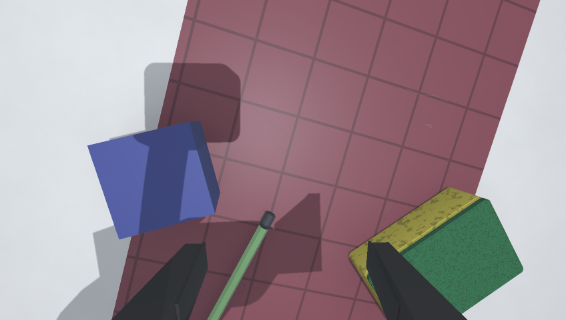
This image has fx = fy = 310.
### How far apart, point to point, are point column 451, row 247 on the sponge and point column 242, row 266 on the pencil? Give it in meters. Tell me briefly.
Looks like 0.139 metres.

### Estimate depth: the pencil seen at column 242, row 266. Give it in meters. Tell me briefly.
I'd say 0.219 metres.

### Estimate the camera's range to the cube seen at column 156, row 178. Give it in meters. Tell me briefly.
Approximately 0.161 metres.

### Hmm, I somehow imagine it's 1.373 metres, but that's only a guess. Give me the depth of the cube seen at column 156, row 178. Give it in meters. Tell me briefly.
0.161 metres from the camera.

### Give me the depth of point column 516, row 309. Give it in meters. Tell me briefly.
Roughly 0.265 metres from the viewpoint.

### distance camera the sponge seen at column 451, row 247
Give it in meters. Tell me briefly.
Its depth is about 0.203 metres.

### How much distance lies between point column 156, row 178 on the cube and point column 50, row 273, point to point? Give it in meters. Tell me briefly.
Somewhere around 0.121 metres.

